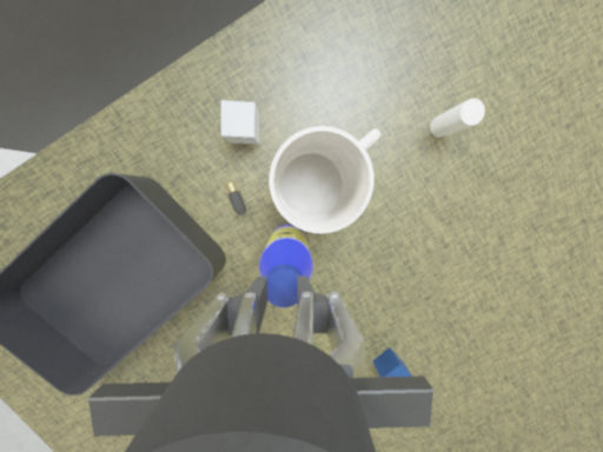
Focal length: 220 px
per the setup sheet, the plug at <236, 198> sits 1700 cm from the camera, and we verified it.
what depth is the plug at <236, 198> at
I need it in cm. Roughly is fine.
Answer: 1700 cm can't be right. It looks like about 28 cm.
